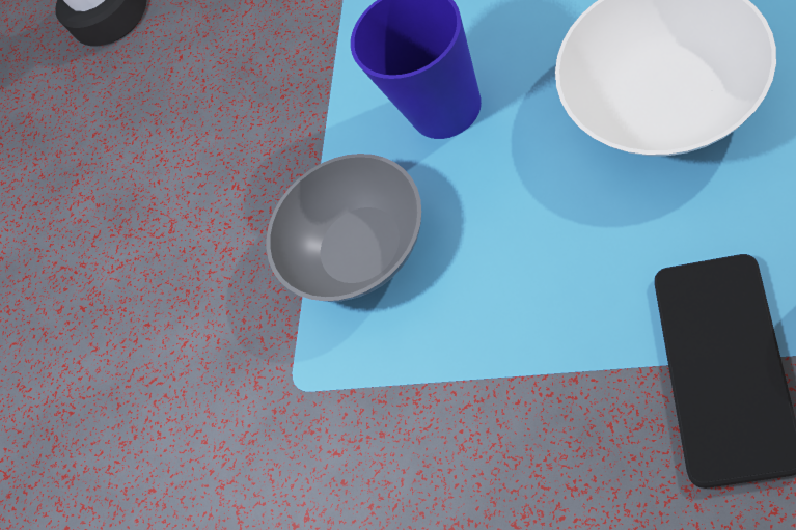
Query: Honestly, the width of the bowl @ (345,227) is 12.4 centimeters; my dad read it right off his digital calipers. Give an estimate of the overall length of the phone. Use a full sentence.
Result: The overall length of the phone works out to 15.8 centimeters.
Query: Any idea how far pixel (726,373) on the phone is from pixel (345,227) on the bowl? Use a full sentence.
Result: Between pixel (726,373) on the phone and pixel (345,227) on the bowl, the distance is 33.5 centimeters.
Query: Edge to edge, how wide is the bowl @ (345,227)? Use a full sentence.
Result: The bowl @ (345,227) measures 12.4 centimeters across.
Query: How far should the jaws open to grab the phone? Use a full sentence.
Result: The true width of the phone is 7.6 centimeters.
